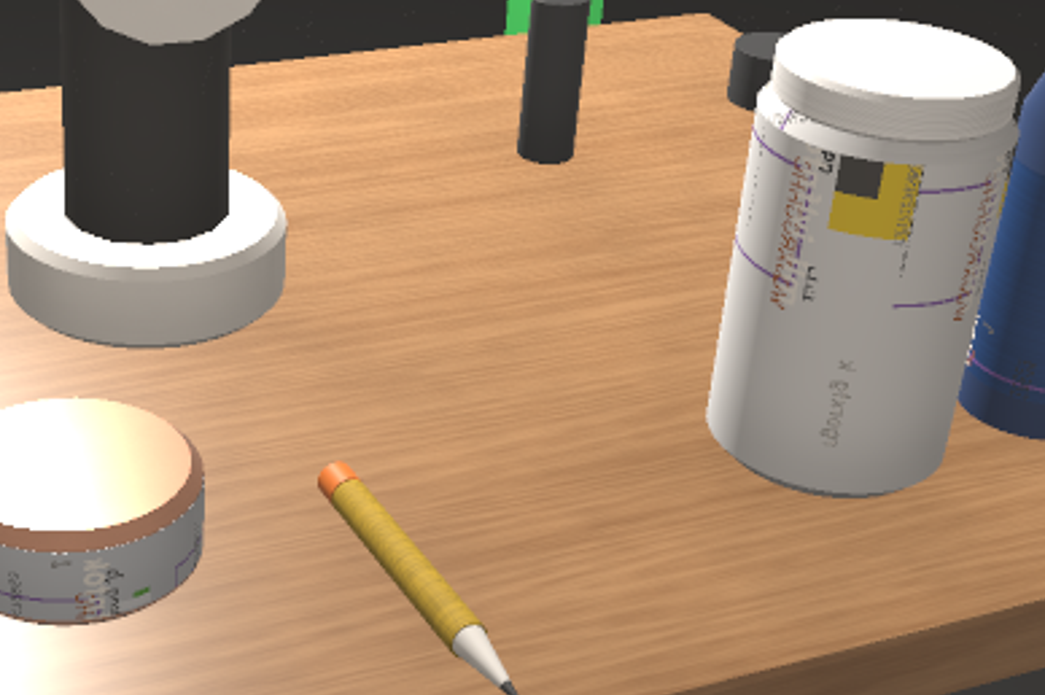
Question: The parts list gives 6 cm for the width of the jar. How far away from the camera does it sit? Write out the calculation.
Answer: True span = 6.0 cm (your figure)
Edge pixels: (740, 229), (981, 286)
Apparent span = √((981 - 740)² + (286 - 229)²) = 248 px
Focal length ≈ 1900 px
Distance = focal length · true span / apparent span = 1900 · 6.0 / 248 = 46.0 cm
